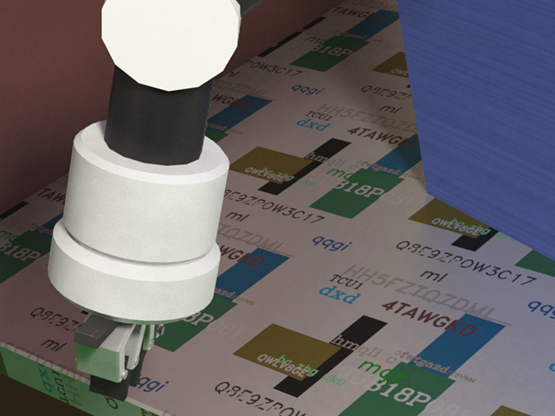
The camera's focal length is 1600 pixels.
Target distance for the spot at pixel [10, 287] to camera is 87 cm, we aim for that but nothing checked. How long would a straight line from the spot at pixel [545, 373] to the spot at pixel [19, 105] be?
Roughly 48 cm.

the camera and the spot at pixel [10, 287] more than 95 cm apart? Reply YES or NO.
YES

